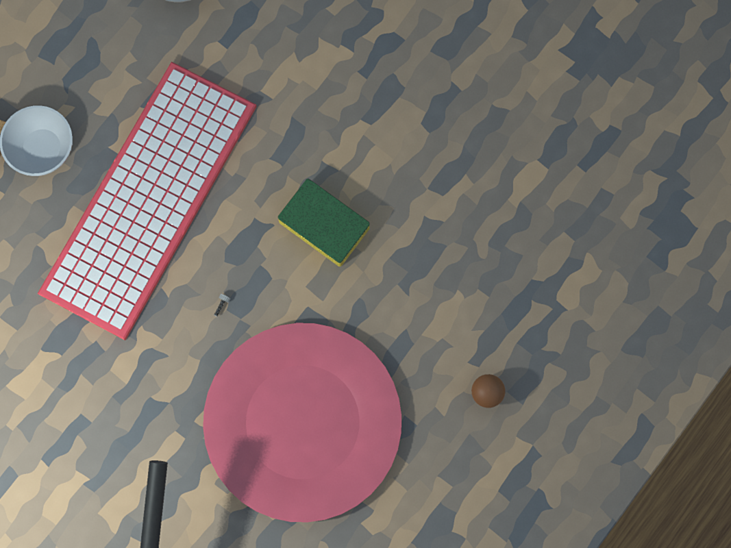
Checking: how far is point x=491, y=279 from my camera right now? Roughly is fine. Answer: about 1.7 m
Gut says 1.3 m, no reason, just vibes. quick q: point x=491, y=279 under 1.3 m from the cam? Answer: no
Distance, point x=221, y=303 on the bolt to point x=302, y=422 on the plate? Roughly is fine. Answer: about 0.2 m
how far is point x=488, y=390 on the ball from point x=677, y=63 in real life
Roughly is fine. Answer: about 0.5 m
